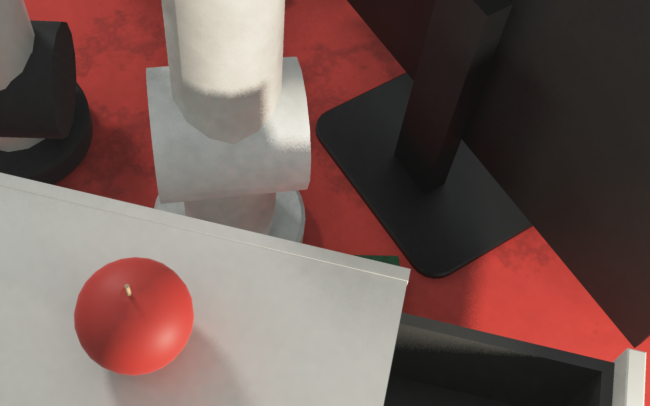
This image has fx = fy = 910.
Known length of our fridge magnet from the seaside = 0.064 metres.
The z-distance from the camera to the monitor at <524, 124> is 0.754 metres.
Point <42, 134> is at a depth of 0.833 metres.
